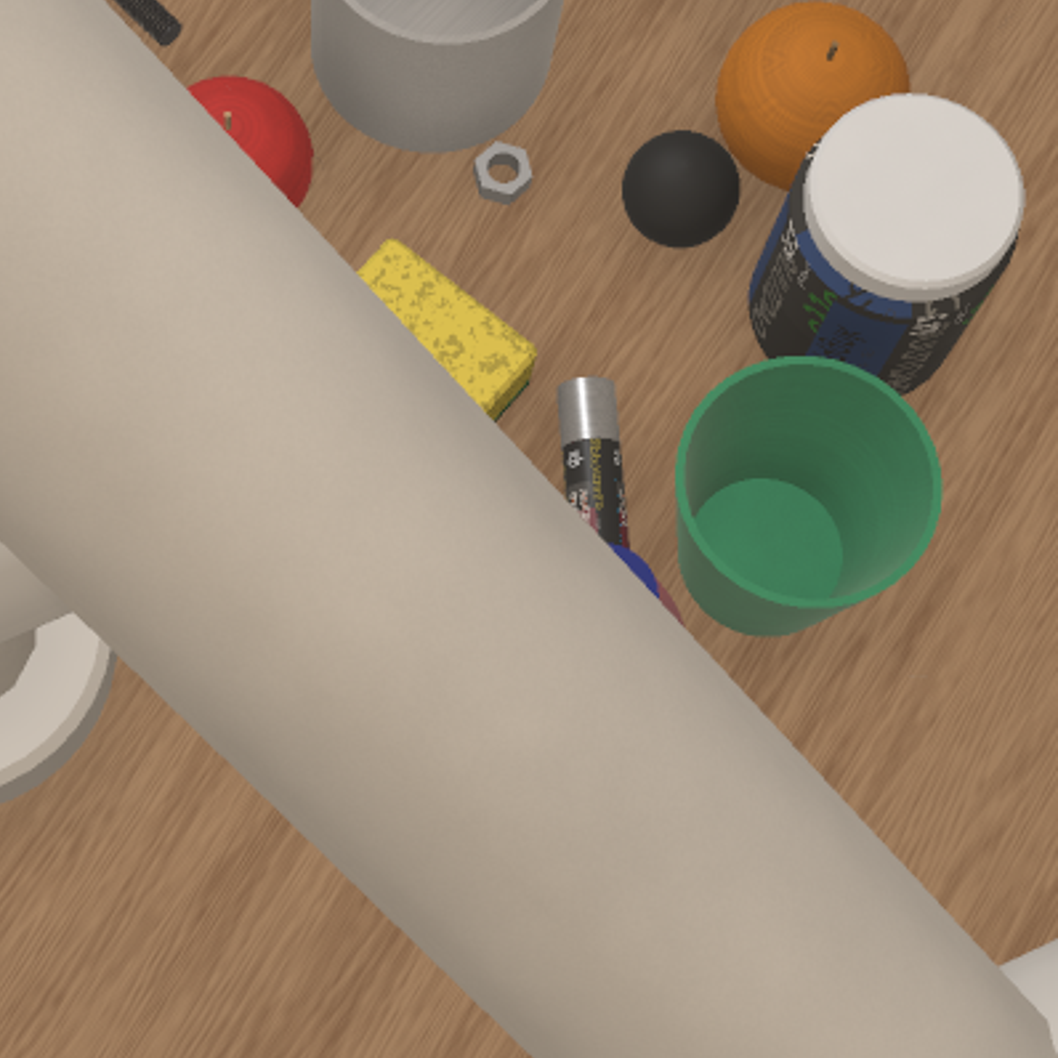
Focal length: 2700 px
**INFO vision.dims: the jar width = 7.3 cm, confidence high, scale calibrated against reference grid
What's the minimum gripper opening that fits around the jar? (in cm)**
7.3

